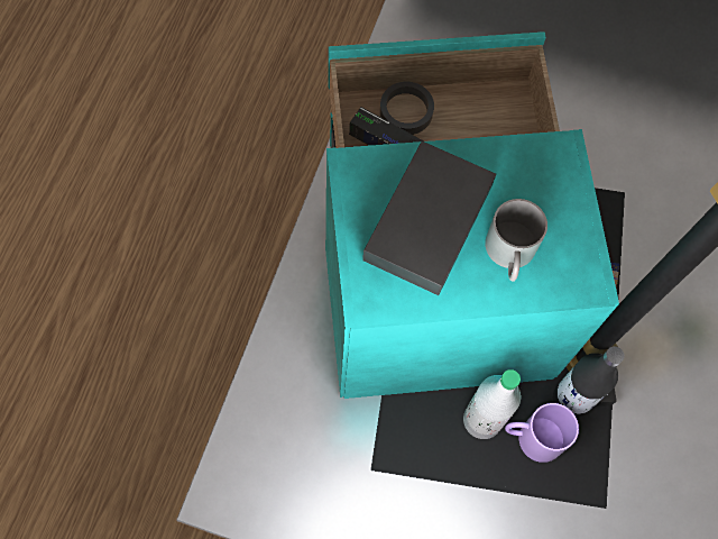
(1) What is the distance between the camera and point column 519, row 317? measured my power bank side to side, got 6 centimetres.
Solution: approx. 152 centimetres
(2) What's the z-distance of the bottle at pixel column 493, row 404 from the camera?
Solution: approx. 168 centimetres
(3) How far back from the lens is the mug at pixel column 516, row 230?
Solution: approx. 155 centimetres
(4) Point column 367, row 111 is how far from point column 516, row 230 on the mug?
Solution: approx. 37 centimetres
